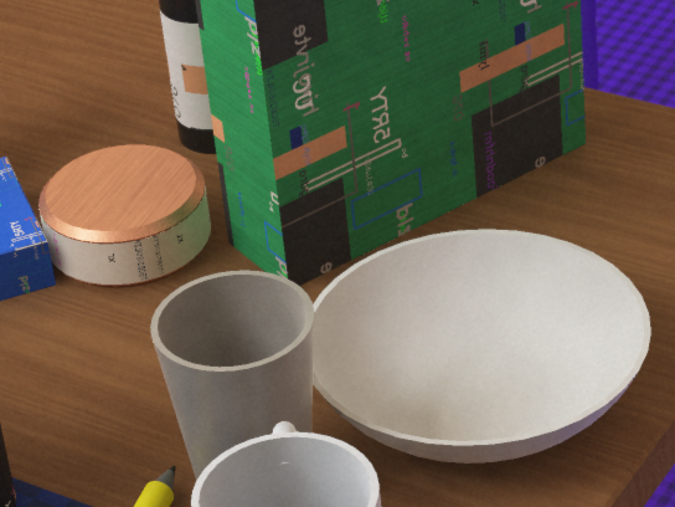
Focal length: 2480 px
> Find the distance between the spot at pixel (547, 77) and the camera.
50 inches.
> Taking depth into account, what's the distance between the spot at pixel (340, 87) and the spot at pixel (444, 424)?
6.8 inches.
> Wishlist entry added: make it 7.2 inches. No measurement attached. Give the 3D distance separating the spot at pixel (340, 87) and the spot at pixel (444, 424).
6.8 inches.
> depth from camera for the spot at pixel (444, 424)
44.5 inches.
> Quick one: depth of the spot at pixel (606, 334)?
45.1 inches.
